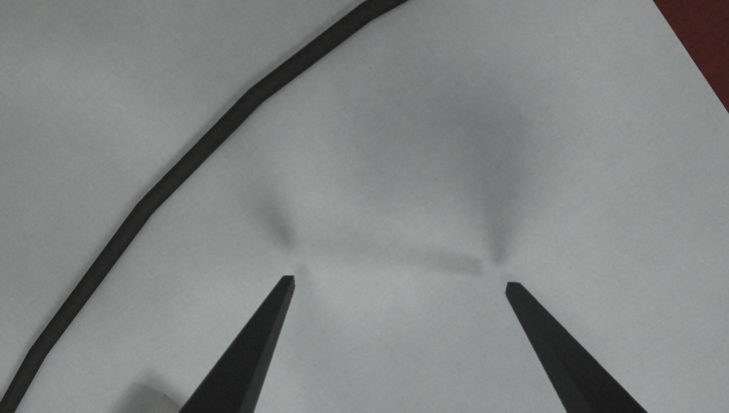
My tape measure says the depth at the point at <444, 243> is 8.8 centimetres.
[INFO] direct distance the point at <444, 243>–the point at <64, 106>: 11 centimetres
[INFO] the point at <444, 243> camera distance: 8.8 centimetres
